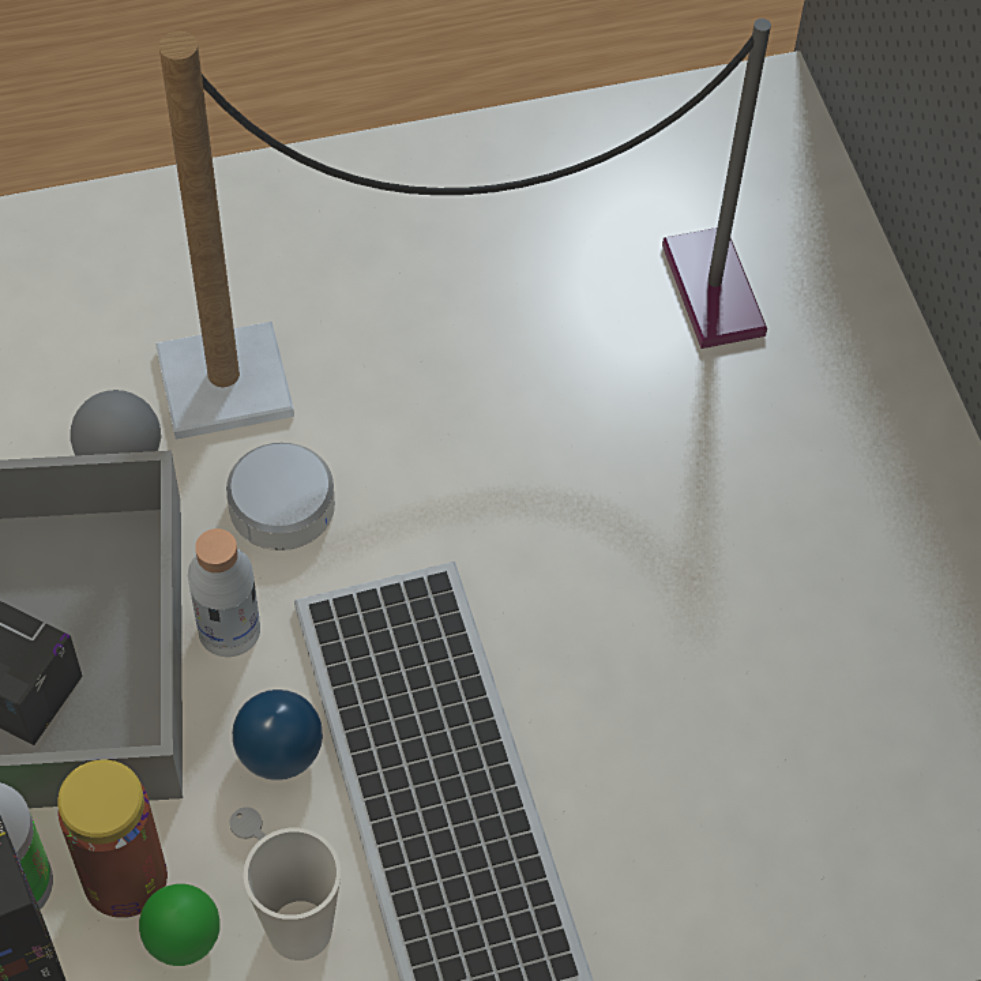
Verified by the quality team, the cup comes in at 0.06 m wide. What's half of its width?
0.03 m.
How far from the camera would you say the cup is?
1.41 m.
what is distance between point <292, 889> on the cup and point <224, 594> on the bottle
0.2 m.
